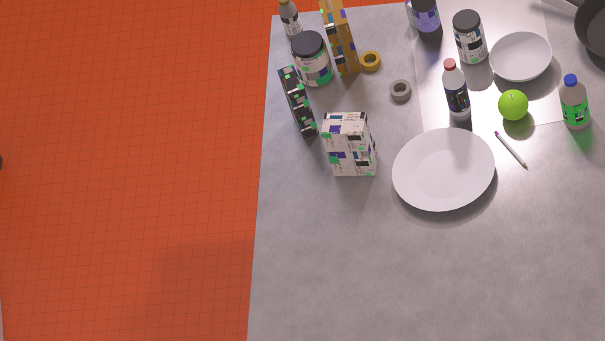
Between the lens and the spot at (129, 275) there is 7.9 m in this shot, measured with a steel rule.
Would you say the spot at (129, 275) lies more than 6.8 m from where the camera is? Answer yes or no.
Yes.
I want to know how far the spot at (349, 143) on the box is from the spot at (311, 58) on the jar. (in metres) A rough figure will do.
Straight line: 0.4 m.
